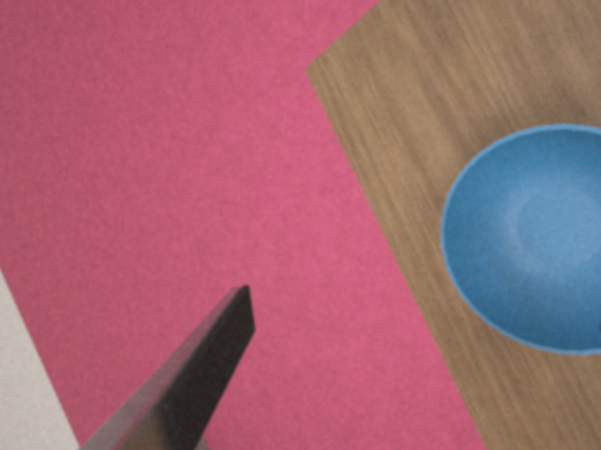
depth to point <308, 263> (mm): 1507
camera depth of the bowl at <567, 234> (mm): 250
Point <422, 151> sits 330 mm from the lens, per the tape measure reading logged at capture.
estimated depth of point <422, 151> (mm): 330
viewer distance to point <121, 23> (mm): 2012
